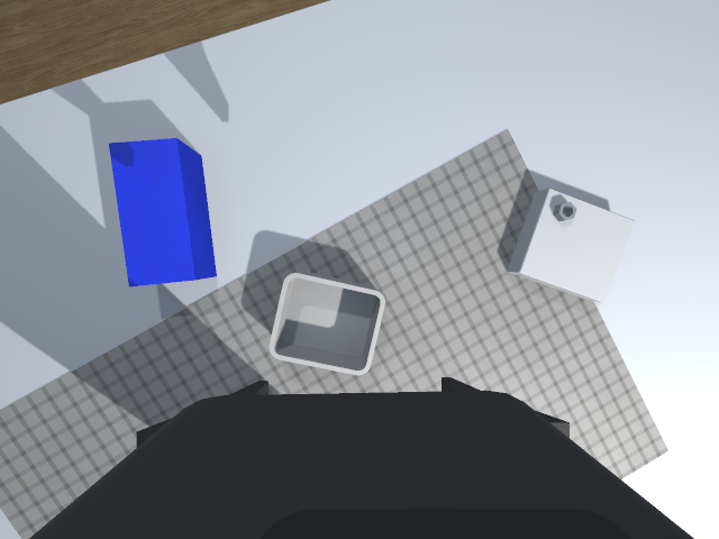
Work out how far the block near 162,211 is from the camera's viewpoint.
9.9 inches.

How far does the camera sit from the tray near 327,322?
12 inches.

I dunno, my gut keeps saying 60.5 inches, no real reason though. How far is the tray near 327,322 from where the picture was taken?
12 inches.

